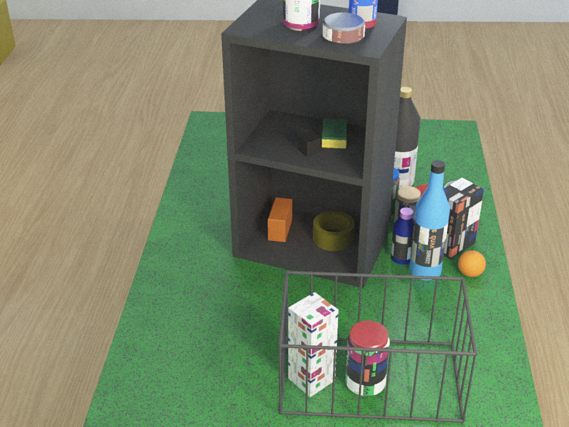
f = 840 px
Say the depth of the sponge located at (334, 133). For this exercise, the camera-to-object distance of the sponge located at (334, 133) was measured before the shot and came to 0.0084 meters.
It looks closer to 1.88 meters, so I'd double-check that 0.0084 meters.
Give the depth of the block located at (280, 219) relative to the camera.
2.03 meters
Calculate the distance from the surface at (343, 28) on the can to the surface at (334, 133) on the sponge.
0.3 meters
